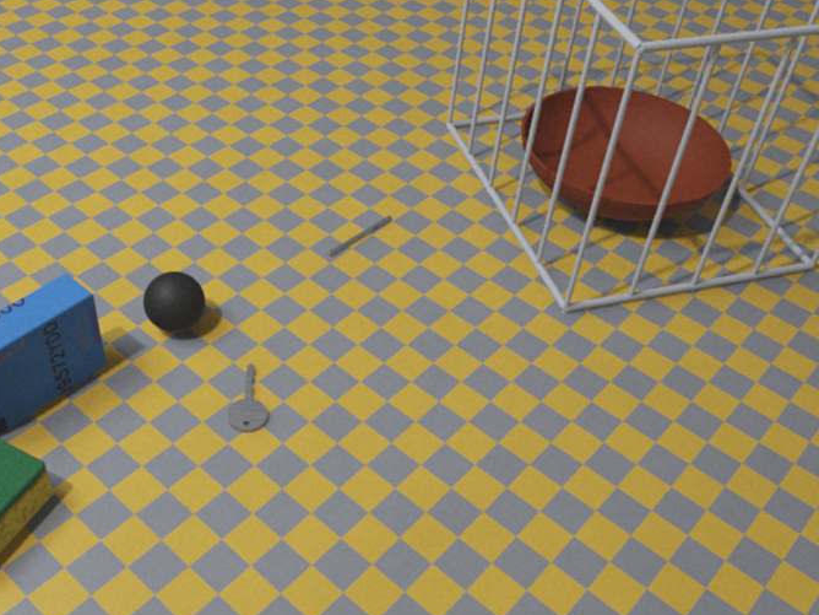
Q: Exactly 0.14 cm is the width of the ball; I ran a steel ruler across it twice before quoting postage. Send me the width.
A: Roughly 4.1 cm. The 0.14 cm figure must have the wrong number or unit.
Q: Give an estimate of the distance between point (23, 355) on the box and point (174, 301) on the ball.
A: 10.7 cm
